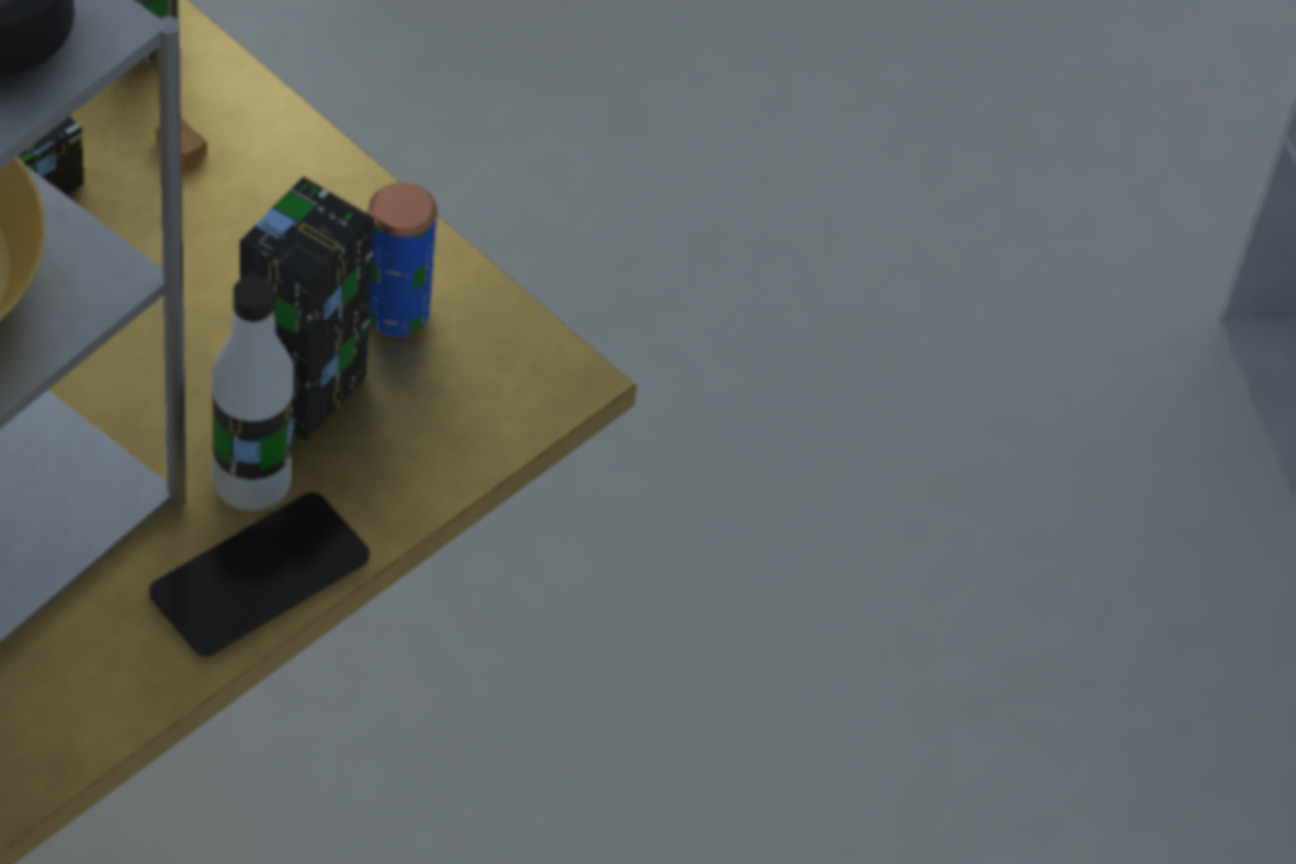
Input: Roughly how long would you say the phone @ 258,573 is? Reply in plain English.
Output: The span of the phone @ 258,573 along its longest direction is 0.16m.
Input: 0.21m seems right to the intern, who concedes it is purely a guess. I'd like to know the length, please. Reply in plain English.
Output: The overall length of the phone @ 258,573 works out to 0.16m.
